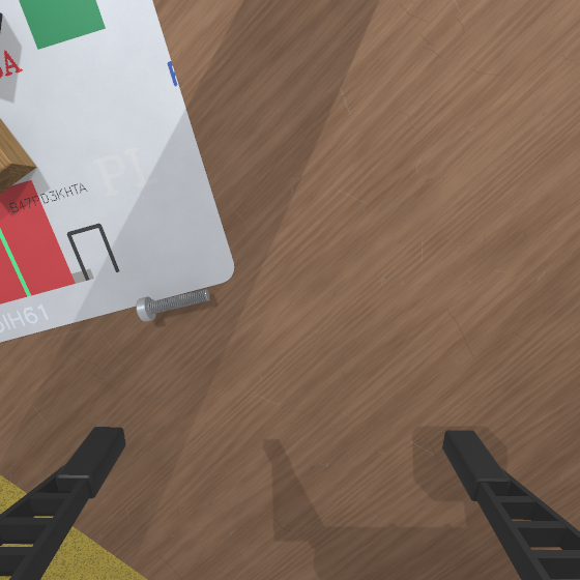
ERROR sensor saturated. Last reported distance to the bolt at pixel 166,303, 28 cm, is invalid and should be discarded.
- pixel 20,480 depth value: 26.6 cm
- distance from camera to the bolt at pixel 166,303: 22.2 cm
